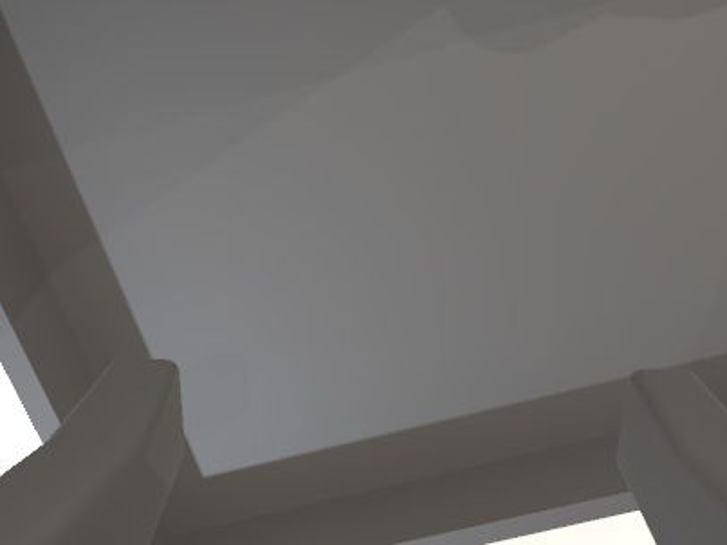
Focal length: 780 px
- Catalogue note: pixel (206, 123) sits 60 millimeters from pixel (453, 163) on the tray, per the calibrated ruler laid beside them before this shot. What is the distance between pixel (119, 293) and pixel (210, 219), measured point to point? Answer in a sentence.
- I get 32 millimeters.
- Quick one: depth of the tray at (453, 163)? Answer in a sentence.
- That's 189 millimeters.
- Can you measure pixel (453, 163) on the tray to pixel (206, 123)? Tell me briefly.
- Straight line: 60 millimeters.
